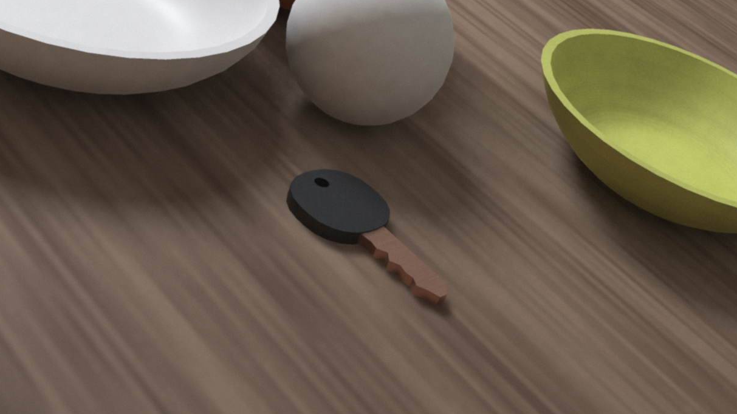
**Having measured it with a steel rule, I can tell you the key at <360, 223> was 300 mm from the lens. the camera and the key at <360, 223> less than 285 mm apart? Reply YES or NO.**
NO

